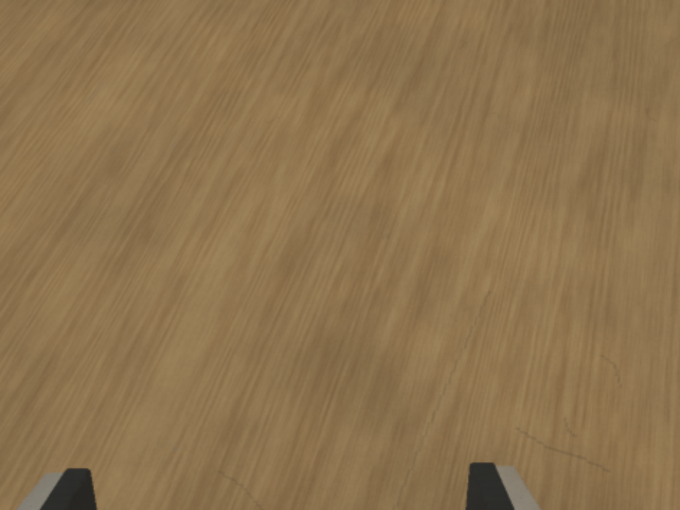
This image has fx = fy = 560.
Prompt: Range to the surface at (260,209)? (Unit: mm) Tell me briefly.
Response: 222 millimeters from the camera.

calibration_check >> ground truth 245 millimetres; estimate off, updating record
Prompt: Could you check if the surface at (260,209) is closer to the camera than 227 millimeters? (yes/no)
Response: No

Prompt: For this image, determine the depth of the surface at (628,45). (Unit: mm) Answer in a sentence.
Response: The depth is 275 millimeters.

